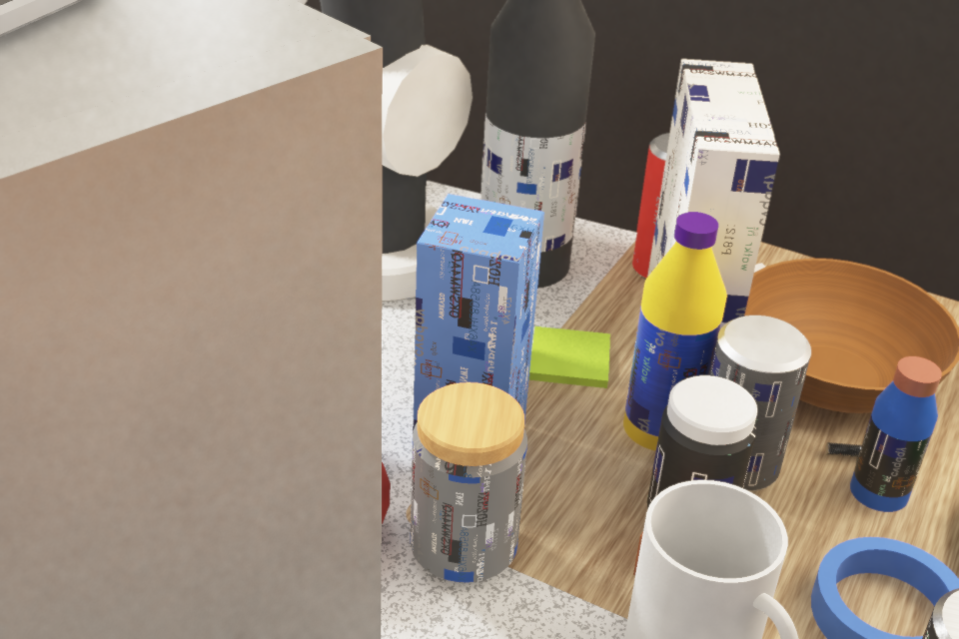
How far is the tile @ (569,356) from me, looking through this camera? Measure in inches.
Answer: 40.5 in
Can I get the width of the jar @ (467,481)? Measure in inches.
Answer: 2.8 in
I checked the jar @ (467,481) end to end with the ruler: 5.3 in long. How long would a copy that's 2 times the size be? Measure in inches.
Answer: 10.6 in
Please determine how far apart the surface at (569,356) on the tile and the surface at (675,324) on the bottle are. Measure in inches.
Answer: 6.5 in
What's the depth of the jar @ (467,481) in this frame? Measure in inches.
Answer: 30.3 in
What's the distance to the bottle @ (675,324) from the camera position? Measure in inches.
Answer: 34.6 in
